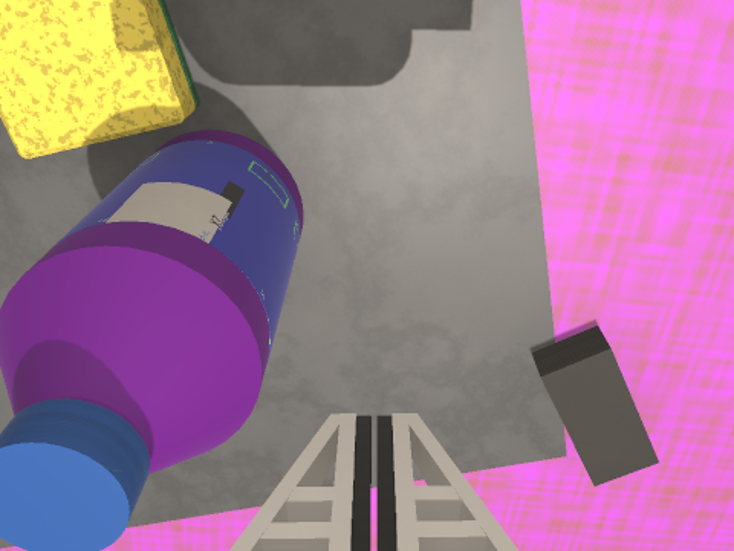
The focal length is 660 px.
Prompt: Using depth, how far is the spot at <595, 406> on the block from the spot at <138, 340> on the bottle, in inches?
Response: 8.2 inches

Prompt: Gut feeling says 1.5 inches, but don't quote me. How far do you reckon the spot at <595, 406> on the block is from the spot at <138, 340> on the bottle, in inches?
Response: 8.2 inches

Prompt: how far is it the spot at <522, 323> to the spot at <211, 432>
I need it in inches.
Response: 6.4 inches

